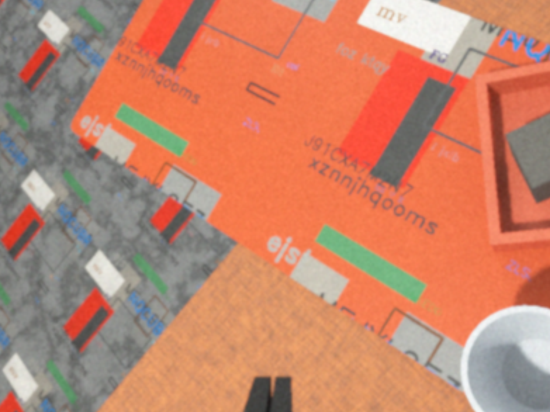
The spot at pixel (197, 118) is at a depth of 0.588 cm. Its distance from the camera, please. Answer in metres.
That 0.588 cm doesn't fit this picture. I'd estimate 0.588 meters.
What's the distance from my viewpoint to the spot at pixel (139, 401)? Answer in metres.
0.544 meters.
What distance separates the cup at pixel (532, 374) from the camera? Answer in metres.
0.41 meters.
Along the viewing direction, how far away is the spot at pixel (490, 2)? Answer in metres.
0.495 meters.
